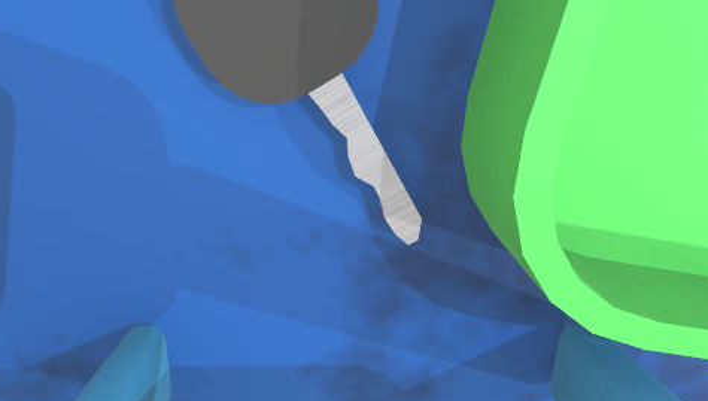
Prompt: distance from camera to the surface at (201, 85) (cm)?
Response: 9 cm

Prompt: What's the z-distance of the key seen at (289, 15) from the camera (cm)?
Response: 8 cm

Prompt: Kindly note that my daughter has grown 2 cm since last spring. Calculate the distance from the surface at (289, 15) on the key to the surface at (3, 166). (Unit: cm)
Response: 5 cm

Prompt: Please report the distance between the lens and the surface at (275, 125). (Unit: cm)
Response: 9 cm

